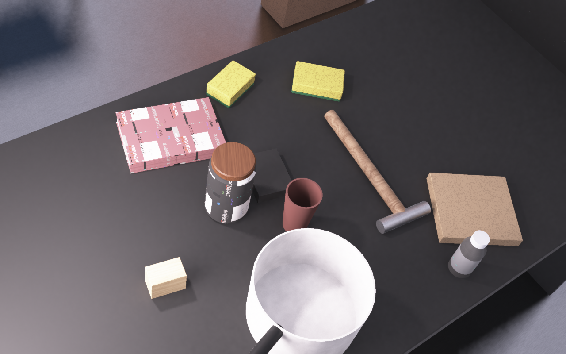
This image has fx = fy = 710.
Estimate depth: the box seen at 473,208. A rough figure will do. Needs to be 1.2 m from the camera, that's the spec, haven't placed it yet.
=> 1.4 m
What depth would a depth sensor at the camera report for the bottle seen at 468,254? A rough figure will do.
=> 1.3 m
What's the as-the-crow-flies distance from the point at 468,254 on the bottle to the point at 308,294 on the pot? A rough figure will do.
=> 0.3 m
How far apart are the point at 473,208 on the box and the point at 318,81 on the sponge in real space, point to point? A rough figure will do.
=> 0.4 m
